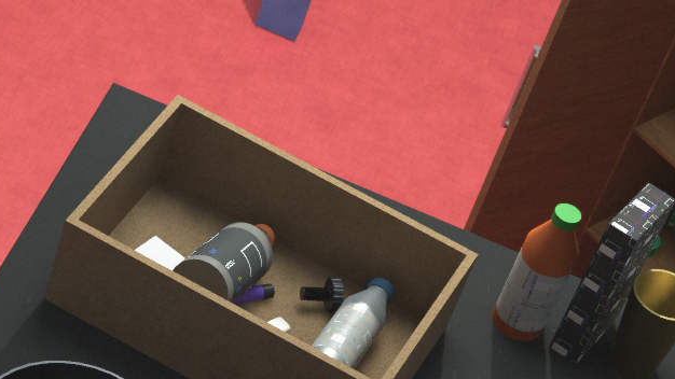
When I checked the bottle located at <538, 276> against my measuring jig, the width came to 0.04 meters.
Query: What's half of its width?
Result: 0.02 meters.
